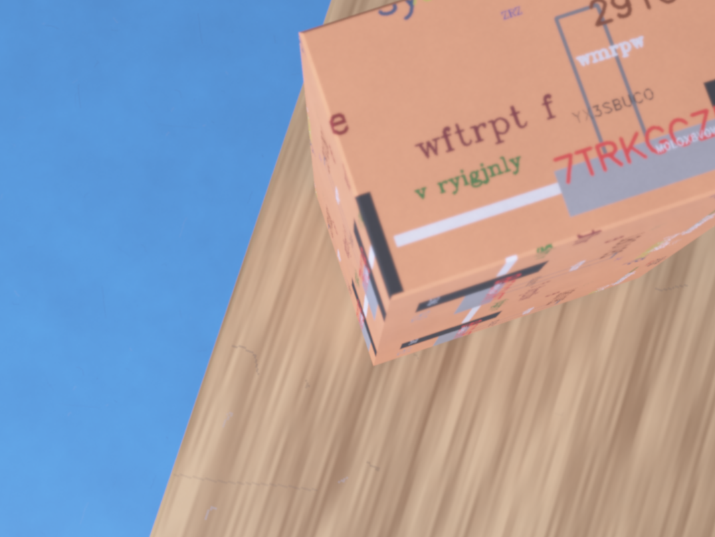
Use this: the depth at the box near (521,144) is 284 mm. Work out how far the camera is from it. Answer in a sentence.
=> You said it's 284 mm.
